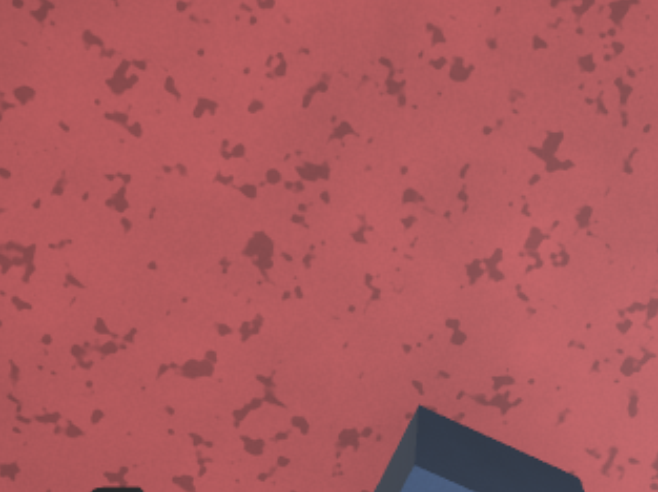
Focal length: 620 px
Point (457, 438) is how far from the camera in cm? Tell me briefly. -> The z-distance from the camera to point (457, 438) is 12 cm.
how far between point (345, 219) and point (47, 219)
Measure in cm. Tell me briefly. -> Going straight from point (345, 219) to point (47, 219) covers 6 cm.
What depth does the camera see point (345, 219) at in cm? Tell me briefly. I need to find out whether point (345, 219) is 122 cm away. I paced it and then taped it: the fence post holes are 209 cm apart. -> Point (345, 219) sits 12 cm from the camera.
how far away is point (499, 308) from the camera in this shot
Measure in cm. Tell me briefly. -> The z-distance from the camera to point (499, 308) is 12 cm.
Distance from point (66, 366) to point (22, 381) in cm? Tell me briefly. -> Measured in 3D, the distance from point (22, 381) to point (66, 366) is 1 cm.
